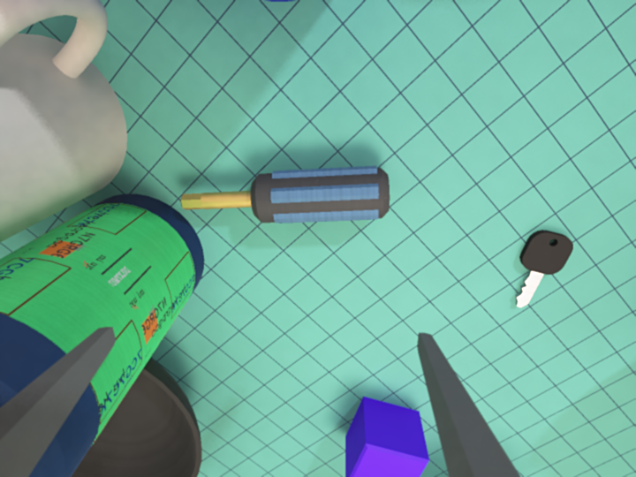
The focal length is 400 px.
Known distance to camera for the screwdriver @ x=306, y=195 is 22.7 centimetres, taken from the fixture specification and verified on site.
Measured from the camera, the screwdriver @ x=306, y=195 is 22.7 centimetres away.
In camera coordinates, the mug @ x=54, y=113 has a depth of 19 centimetres.
